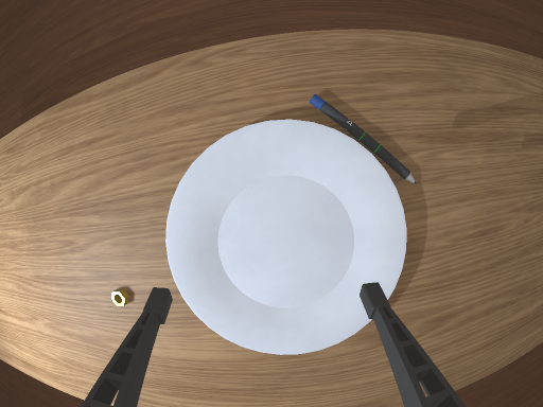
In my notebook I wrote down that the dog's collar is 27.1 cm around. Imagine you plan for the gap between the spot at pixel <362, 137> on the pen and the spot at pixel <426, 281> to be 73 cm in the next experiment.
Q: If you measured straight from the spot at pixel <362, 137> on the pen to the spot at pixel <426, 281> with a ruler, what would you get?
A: ~17.3 cm
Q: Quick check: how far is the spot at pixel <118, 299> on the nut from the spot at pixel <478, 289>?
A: ~44.7 cm
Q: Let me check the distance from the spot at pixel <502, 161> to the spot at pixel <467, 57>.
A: ~13.6 cm
